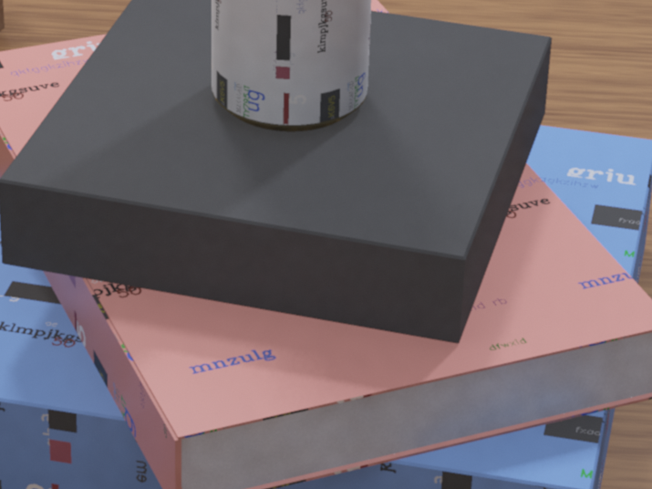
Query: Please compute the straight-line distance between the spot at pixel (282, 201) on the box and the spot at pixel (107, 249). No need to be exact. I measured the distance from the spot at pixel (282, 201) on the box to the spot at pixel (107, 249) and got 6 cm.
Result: 6 cm.
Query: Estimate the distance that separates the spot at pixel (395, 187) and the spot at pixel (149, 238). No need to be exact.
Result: 8 cm.
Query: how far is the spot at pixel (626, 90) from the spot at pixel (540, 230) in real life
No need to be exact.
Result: 26 cm.
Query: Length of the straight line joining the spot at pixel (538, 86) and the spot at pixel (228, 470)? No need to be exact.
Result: 20 cm.
